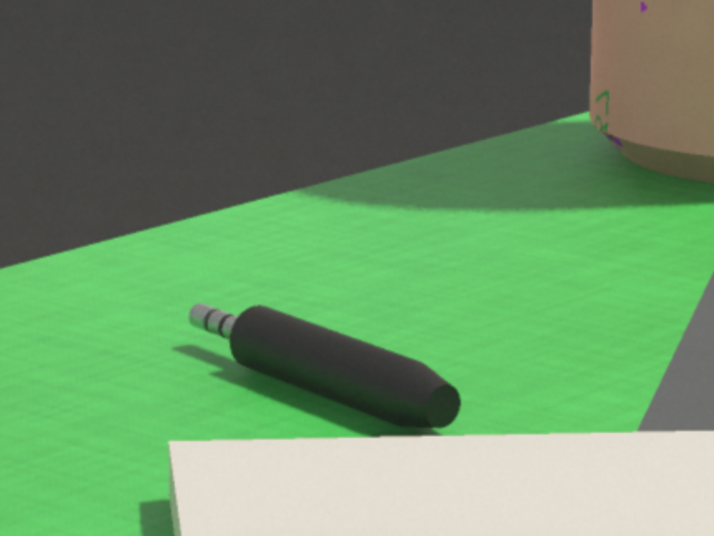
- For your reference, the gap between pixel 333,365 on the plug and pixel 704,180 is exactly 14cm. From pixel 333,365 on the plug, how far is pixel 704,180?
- 14cm.
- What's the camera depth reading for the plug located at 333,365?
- 38.8cm.
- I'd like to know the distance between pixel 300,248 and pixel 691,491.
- 14cm.
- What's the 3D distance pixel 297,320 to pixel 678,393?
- 4.9cm.
